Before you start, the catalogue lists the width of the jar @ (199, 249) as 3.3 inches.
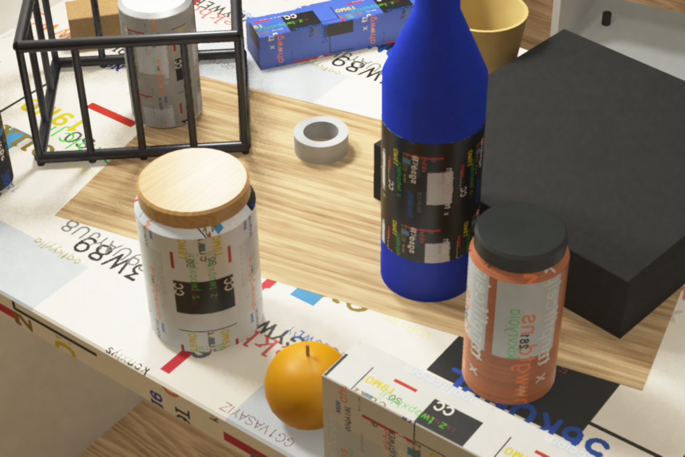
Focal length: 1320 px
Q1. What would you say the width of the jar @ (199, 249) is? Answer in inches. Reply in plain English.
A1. For the jar @ (199, 249), the width is 3.3 inches.

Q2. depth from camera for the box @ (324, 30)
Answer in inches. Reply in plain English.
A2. The camera is separated from the box @ (324, 30) by 50.4 inches.

